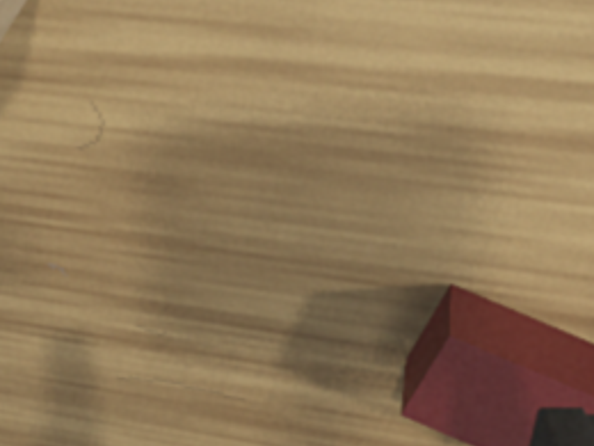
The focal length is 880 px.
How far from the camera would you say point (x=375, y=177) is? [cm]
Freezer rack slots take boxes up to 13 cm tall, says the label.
16.8 cm

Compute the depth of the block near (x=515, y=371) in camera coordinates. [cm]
16.4 cm

